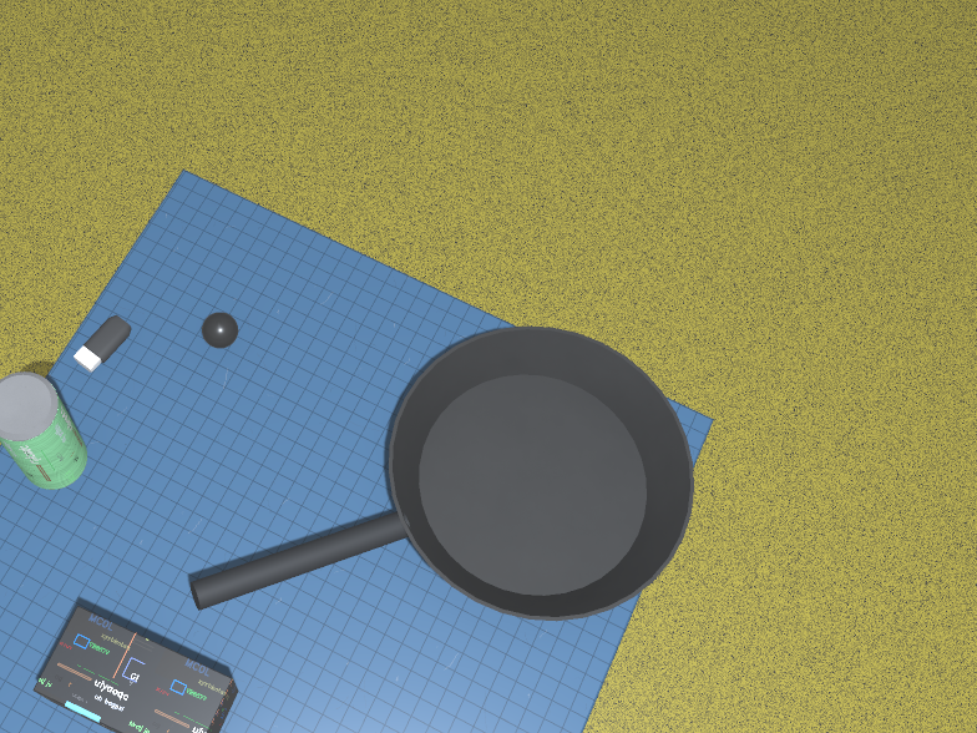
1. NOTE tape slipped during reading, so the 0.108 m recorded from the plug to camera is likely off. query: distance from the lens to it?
Close to 1.034 m.
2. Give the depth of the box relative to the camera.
Estimated at 0.866 m.
